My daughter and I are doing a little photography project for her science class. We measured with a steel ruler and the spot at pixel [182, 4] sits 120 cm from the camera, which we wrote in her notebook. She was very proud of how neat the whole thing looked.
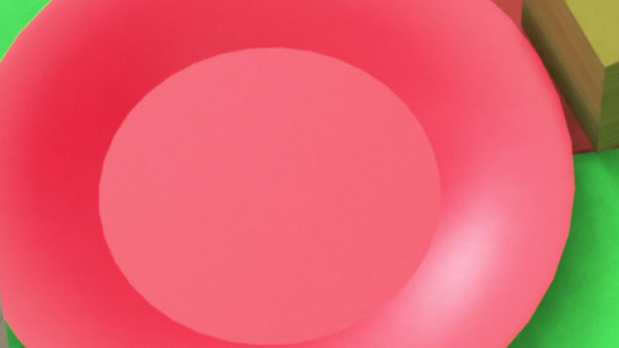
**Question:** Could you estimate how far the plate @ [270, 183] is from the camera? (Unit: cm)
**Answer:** Depth: 117.9 cm.

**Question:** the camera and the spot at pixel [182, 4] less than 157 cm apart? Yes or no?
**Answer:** Yes

